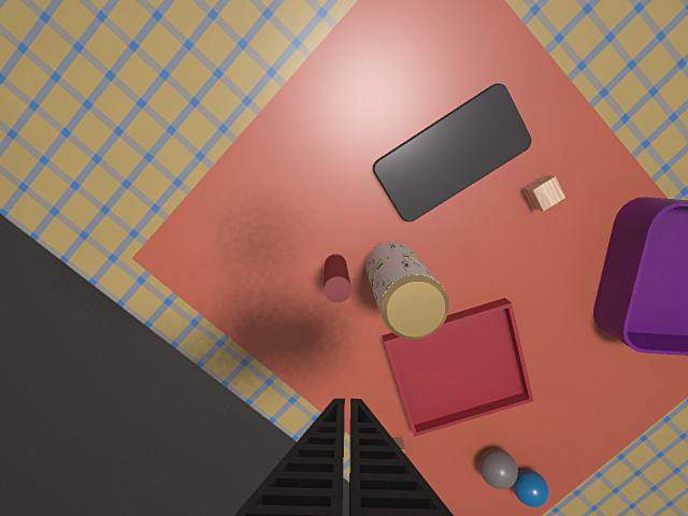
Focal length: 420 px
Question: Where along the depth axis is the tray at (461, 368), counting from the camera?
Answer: 47.9 cm

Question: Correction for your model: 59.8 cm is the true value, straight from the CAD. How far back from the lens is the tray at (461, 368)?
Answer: 59.8 cm

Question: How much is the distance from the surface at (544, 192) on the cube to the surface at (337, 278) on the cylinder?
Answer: 28.1 cm

